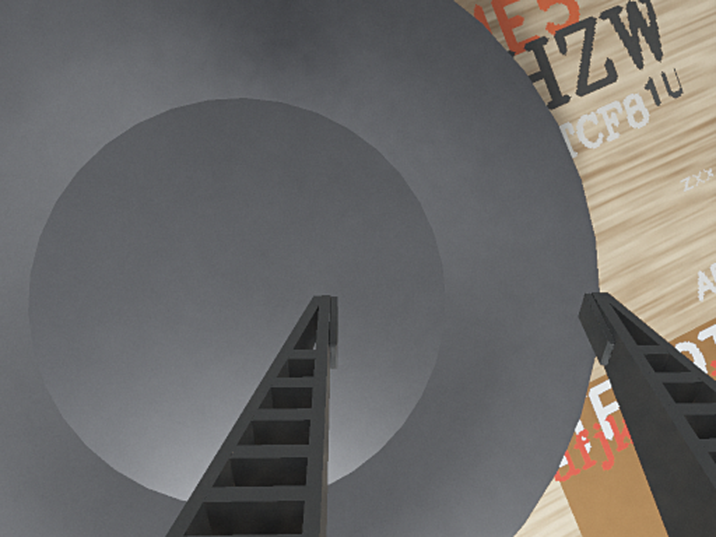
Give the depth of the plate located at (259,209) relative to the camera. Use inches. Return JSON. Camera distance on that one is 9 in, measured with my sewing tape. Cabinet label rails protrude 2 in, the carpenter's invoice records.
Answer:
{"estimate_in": 9}
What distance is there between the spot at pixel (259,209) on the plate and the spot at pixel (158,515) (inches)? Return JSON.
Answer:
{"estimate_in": 4.7}
